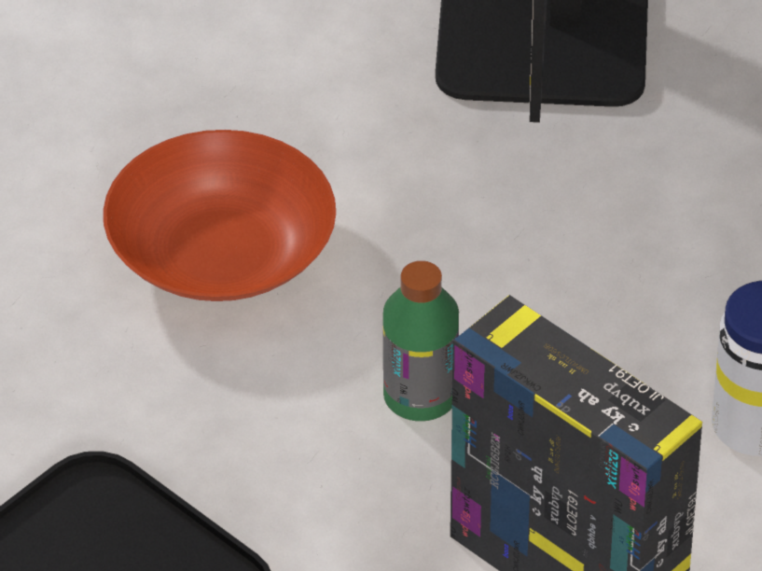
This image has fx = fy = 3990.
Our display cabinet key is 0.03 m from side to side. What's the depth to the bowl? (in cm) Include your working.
Real span: about 17.8 cm
Endpoints: (103, 215), (335, 215)
Apparent span = 335 - 103 = 232 px
Depth = focal length * real span / apparent span = 3990 * 17.8 / 232 = 306.1 cm
